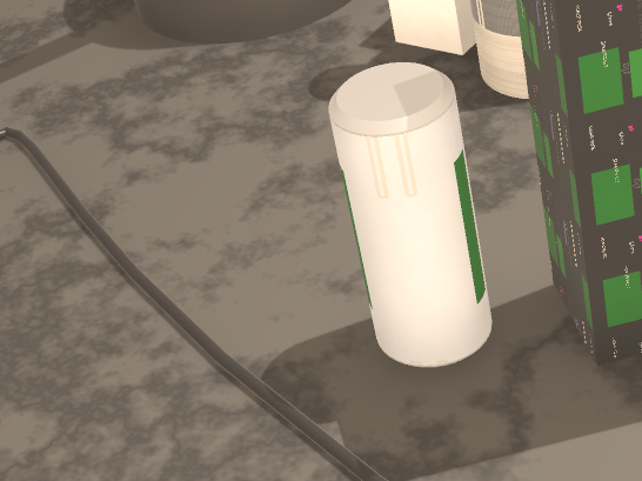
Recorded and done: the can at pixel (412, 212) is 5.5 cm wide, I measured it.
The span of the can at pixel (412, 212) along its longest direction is 14.9 cm.
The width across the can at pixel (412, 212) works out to 5.5 cm.
